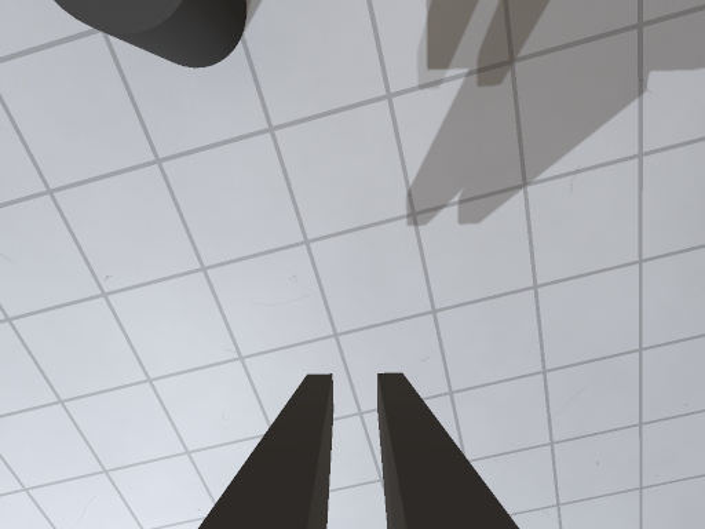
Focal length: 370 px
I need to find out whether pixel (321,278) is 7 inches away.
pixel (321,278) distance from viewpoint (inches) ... 6
